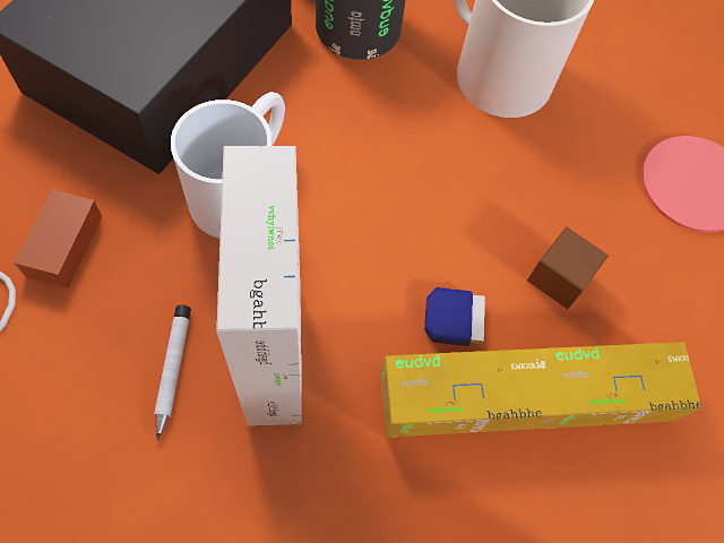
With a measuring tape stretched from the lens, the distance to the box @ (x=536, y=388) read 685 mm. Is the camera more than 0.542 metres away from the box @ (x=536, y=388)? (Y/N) Y.
